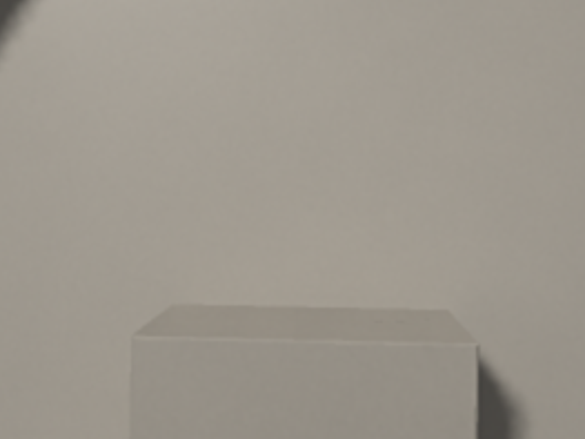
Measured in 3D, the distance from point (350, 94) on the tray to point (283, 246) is 0.9 in.
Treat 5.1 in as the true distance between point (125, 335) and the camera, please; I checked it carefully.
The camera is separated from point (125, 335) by 5.1 in.
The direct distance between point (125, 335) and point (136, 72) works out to 1.5 in.
